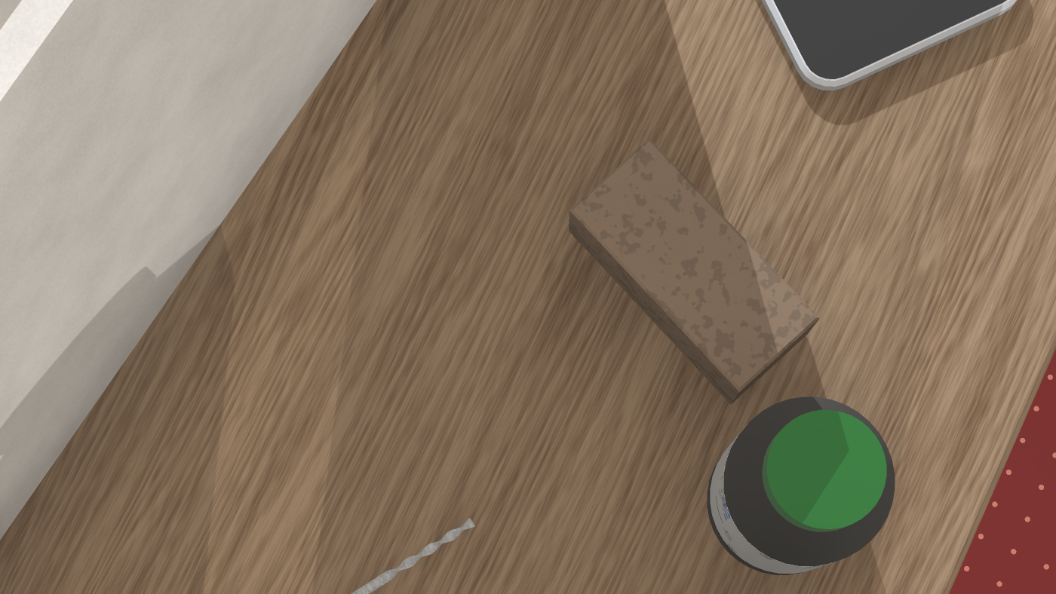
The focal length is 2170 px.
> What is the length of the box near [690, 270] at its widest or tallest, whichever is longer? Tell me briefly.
Along its longest axis, the box near [690, 270] measures 0.074 meters.
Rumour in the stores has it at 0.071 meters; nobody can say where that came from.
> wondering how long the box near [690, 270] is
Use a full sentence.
The overall length of the box near [690, 270] works out to 0.074 meters.
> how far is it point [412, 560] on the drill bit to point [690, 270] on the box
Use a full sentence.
As the crow flies, point [412, 560] on the drill bit to point [690, 270] on the box is 0.122 meters.
